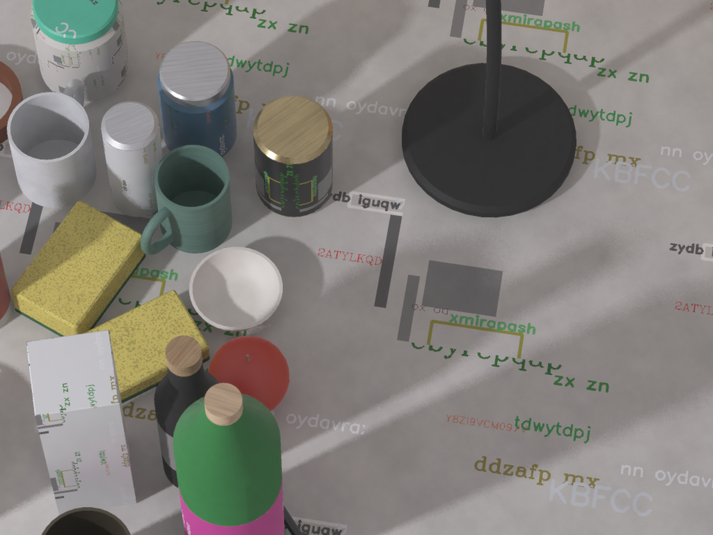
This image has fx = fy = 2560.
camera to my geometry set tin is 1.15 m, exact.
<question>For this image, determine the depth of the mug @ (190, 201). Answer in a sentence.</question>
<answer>The mug @ (190, 201) sits 2.45 m from the camera.</answer>
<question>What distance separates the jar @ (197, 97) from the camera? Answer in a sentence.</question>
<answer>Relative to the camera, the jar @ (197, 97) sits at a depth of 2.37 m.</answer>
